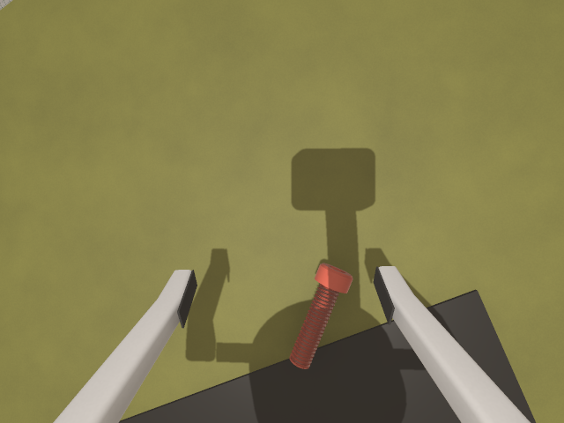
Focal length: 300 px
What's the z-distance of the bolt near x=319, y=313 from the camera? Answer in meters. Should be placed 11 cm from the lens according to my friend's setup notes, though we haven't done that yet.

0.156 m

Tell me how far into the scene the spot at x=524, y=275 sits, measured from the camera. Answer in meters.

0.162 m

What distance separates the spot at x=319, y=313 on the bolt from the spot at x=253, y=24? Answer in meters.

0.17 m

